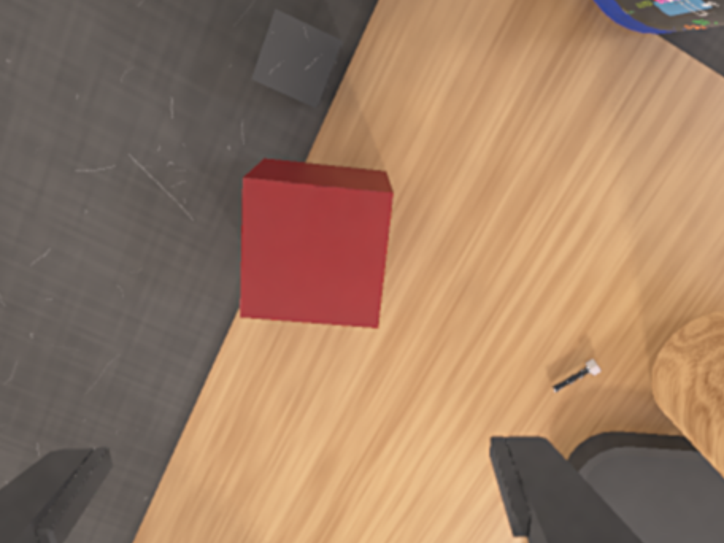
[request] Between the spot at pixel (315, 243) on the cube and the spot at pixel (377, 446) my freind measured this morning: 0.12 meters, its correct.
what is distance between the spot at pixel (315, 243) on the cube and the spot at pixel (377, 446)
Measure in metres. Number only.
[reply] 0.12
